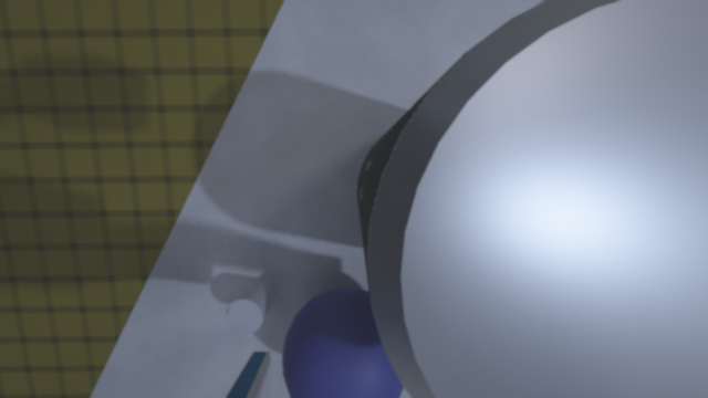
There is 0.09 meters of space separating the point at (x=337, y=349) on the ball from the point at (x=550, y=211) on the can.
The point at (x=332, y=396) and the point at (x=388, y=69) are 0.14 meters apart.
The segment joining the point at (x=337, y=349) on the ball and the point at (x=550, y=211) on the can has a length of 0.09 meters.
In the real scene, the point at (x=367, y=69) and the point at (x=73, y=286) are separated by 0.2 meters, point to point.
